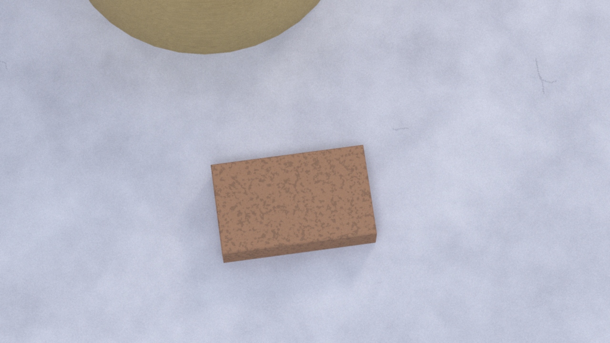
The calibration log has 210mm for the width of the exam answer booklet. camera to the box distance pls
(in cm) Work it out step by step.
True span ≈ 6.2 cm
Opposite edges: (287, 155), (300, 252)
Apparent span = √((300 − 287)² + (252 − 155)²) = 98 px
Focal length ≈ 1850 px
Depth = focal length × true span ÷ apparent span = 1850 × 6.2 ÷ 98 = 117.0 cm
